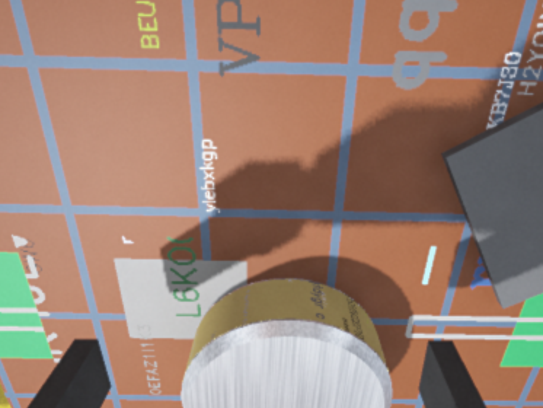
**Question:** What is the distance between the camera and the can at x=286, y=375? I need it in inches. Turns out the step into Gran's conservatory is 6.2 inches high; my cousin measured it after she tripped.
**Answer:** 5.8 inches

